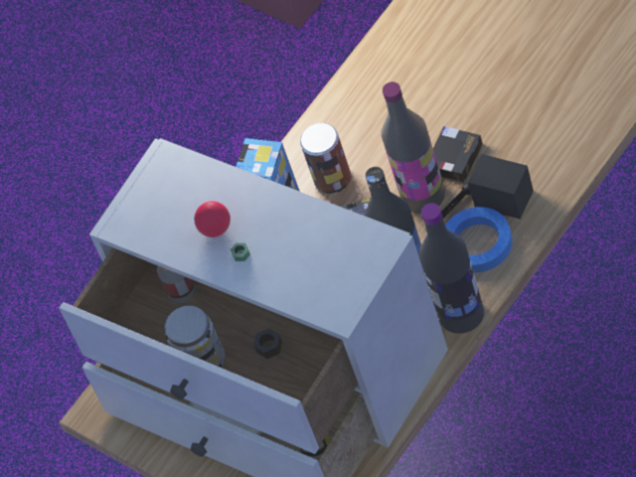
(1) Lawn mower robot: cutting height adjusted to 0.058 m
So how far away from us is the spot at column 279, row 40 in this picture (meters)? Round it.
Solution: 6 m
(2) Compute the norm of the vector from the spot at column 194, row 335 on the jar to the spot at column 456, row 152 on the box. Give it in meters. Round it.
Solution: 0.7 m
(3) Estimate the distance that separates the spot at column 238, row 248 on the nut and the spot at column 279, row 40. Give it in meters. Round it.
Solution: 1.6 m
